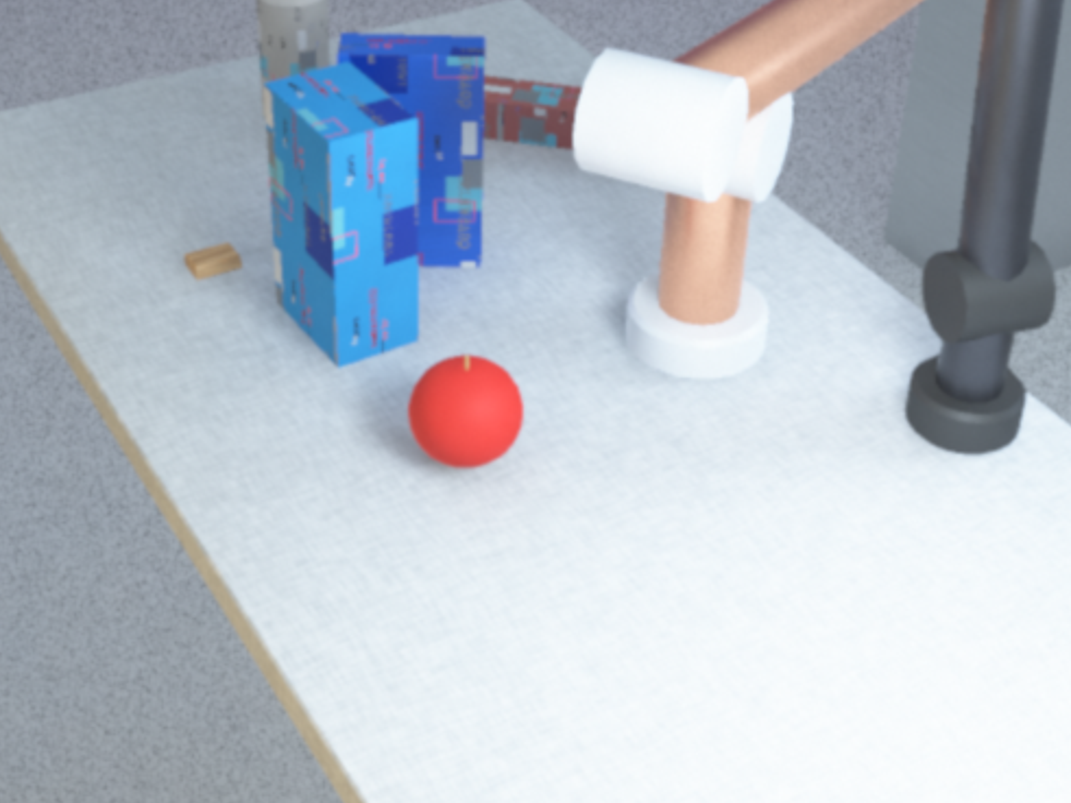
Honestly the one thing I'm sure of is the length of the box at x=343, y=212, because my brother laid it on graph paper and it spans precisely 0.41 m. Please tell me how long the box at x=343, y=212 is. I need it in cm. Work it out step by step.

Real size = 41.0 cm (given)
Answer: 41.0 cm
